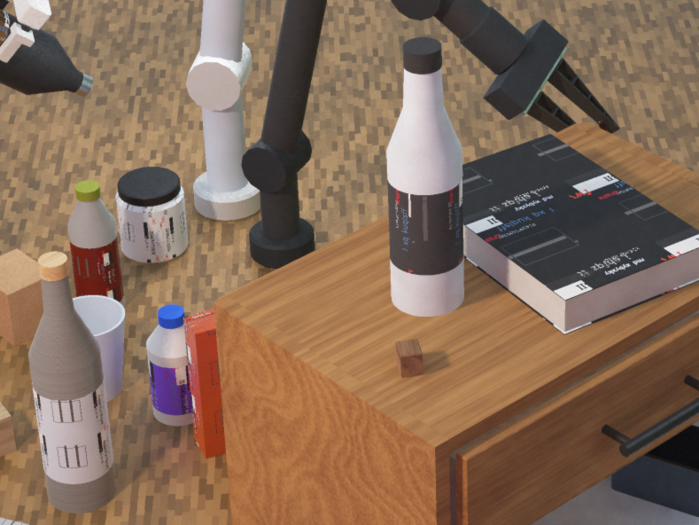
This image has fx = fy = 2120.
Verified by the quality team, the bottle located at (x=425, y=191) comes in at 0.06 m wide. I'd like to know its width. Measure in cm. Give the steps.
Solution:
True size ≈ 6.0 cm (your figure)
So the width is 6.0 cm.
